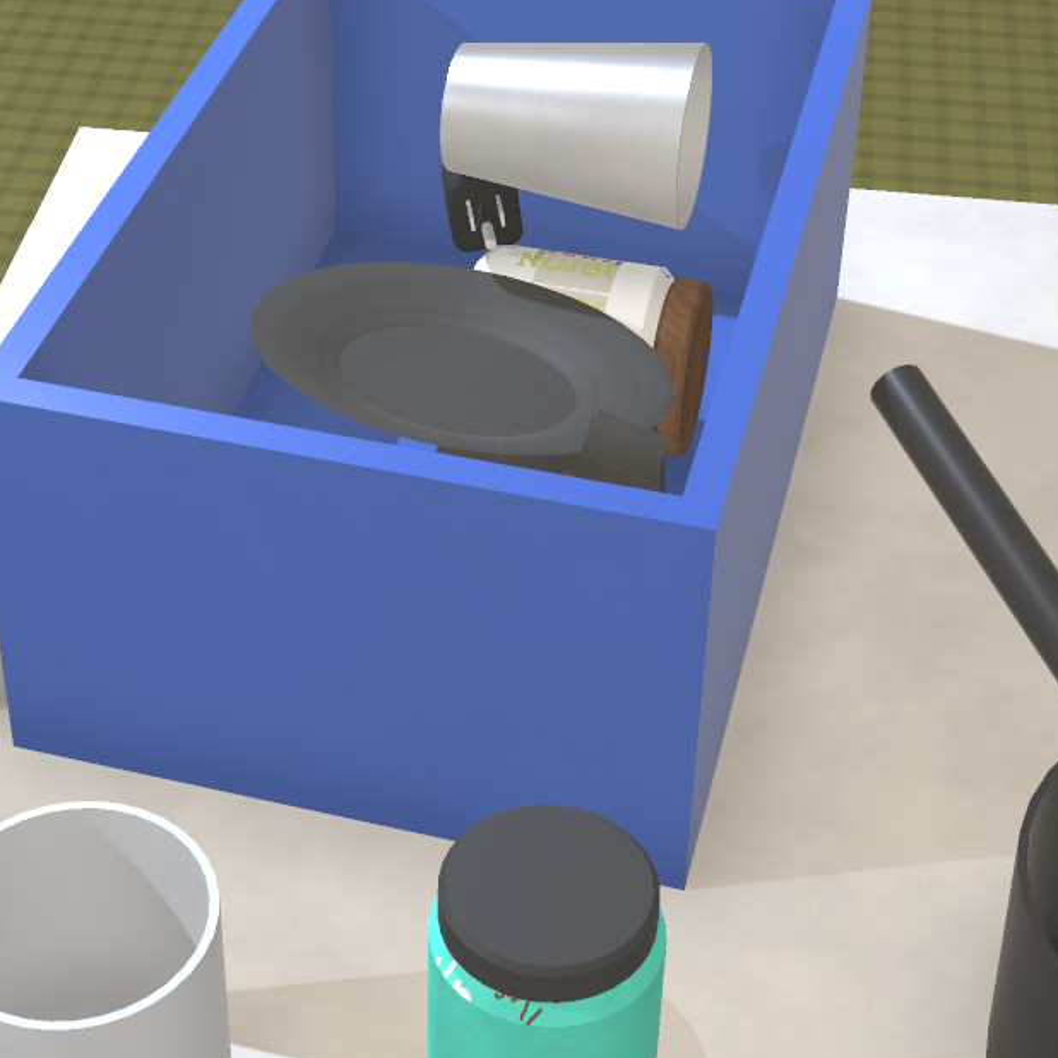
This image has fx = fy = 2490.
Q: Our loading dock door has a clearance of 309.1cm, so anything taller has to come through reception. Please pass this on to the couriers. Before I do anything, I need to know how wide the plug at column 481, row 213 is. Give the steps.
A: Distance ≈ 105.5 cm
Endpoints: (448, 210), (517, 201)
Size in the image = √((517 - 448)² + (210 - 201)²) = 70 px
Real size = distance × size in the image / focal length = 105.5 × 70 / 2490 = 3.0 cm
